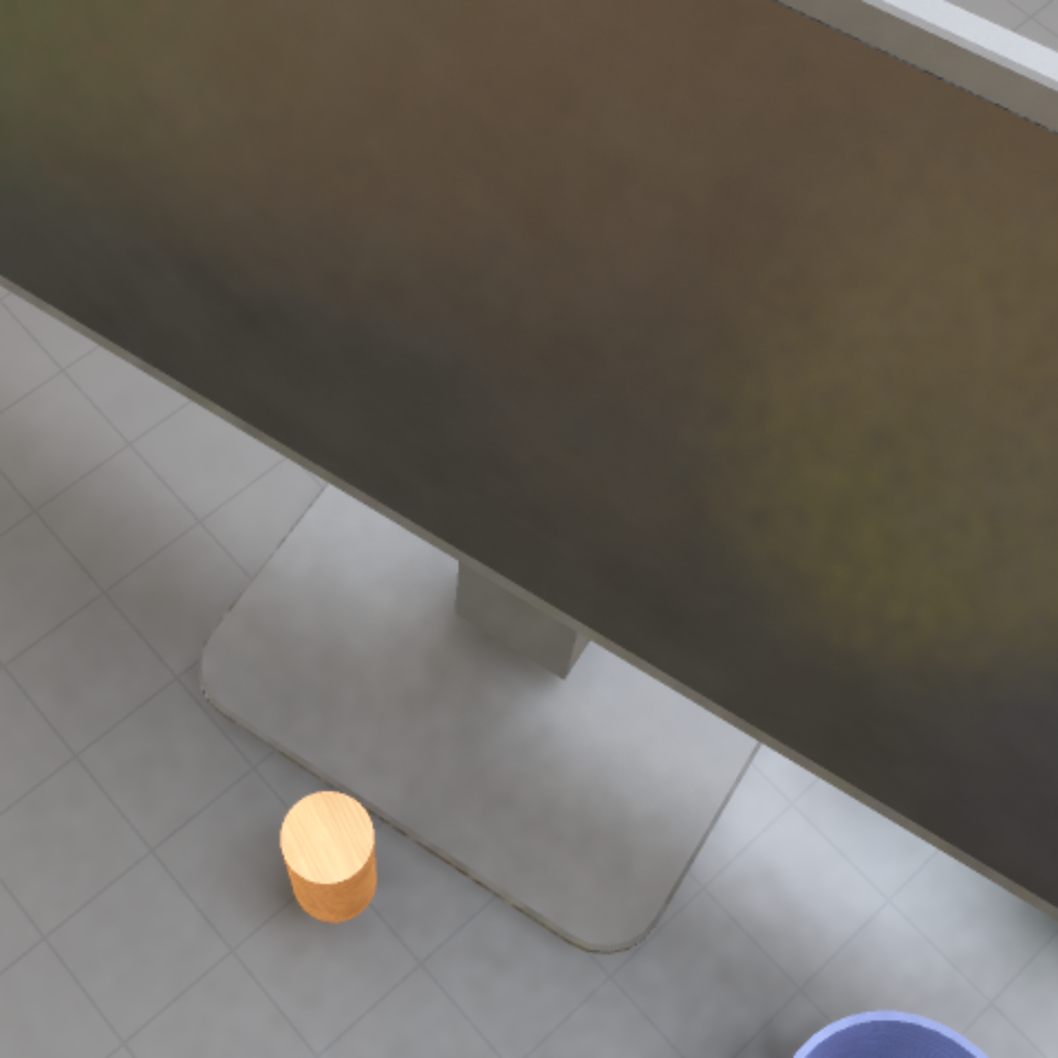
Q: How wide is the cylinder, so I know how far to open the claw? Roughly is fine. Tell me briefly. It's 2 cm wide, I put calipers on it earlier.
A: 2 cm wide.
